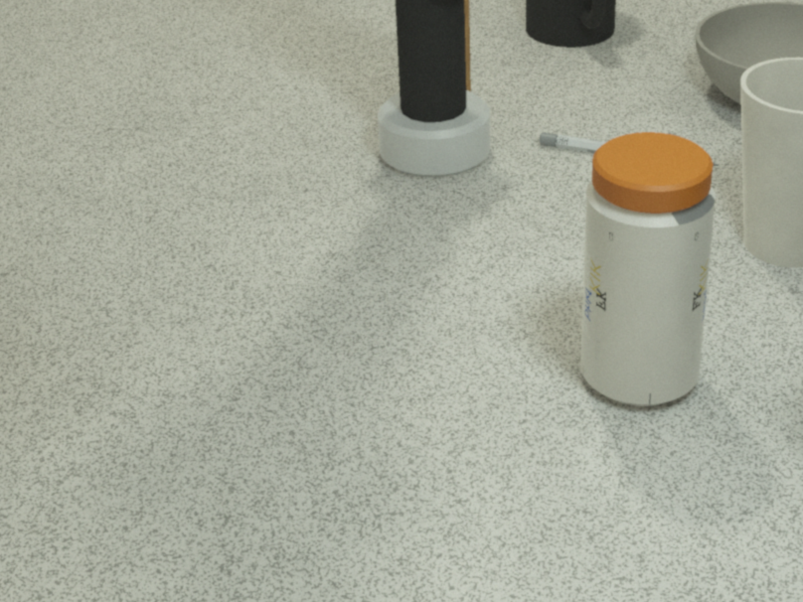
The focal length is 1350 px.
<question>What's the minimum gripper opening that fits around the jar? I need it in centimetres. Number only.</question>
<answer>6</answer>
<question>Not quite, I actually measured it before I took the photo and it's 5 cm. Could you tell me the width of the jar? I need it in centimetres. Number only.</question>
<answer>5</answer>
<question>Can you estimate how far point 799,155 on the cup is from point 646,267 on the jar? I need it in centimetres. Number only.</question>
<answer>13.4</answer>
